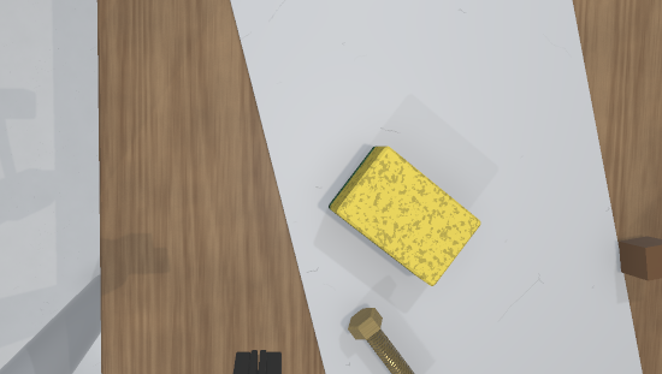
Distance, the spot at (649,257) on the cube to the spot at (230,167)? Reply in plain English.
Just about 36.1cm.

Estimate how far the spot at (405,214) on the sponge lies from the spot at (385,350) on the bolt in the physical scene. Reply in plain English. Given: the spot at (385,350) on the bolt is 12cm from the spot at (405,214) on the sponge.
It comes to 12cm.

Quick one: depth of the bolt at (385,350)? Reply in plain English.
The depth is 42.5cm.

